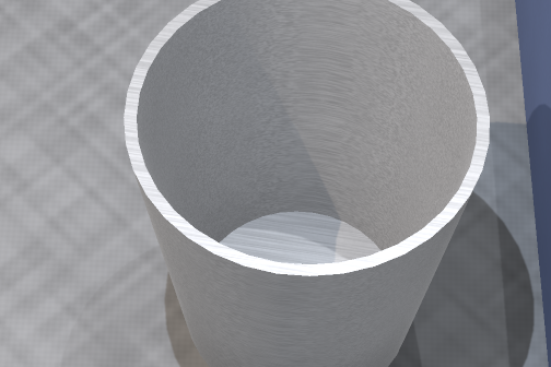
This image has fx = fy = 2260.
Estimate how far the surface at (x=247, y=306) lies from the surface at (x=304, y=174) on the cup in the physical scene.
8.2 centimetres
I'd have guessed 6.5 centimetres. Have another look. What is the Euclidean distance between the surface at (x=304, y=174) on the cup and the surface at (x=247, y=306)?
8.2 centimetres
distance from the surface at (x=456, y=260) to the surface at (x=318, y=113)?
6.1 centimetres
